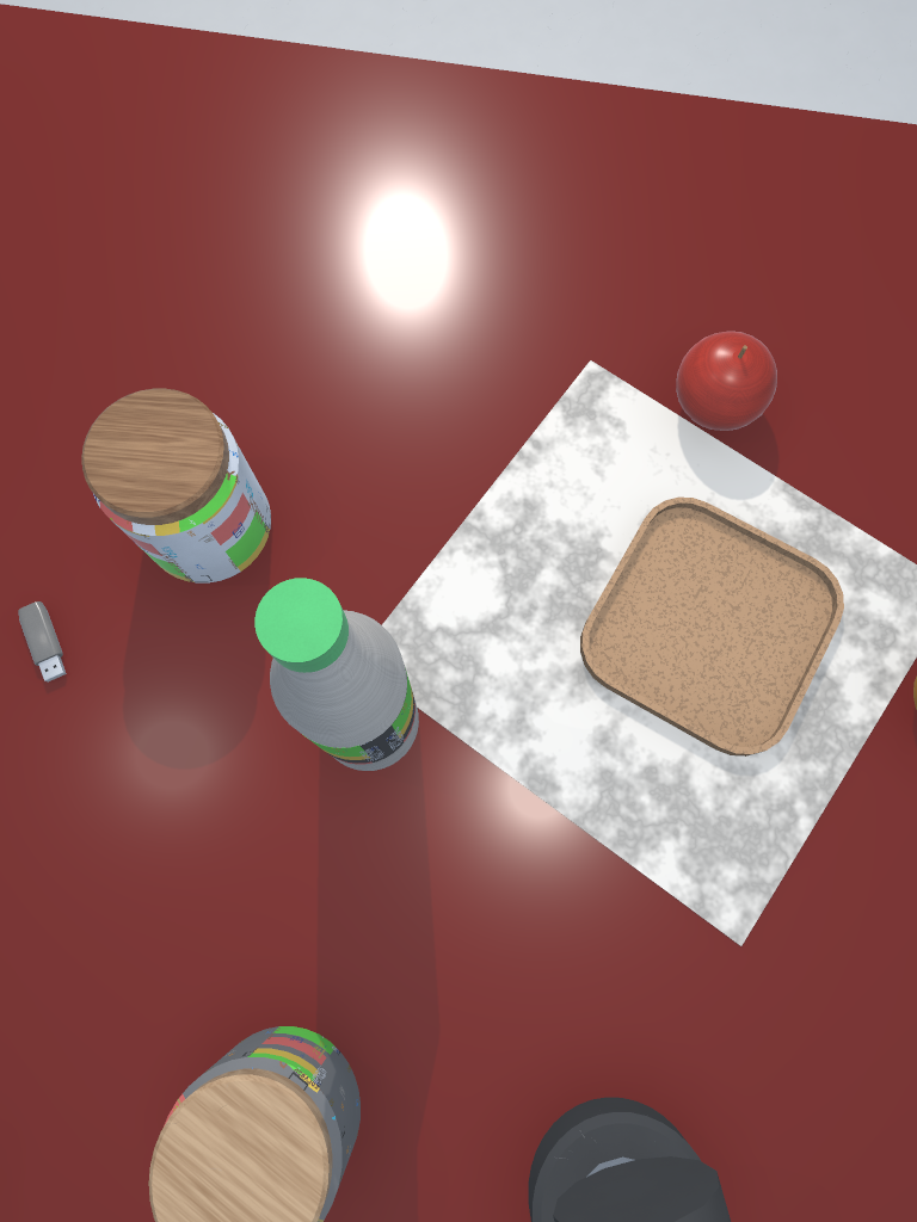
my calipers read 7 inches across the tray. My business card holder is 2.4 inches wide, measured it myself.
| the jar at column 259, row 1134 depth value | 19.2 inches. |
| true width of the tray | 7 inches. |
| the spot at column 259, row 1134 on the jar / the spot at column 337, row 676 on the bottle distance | 11 inches. |
